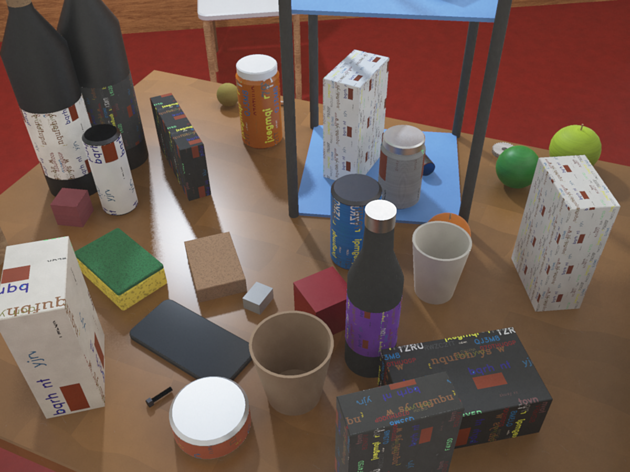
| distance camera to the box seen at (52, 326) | 62.2 cm |
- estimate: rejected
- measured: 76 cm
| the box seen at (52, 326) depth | 76 cm |
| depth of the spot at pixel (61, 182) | 119.3 cm |
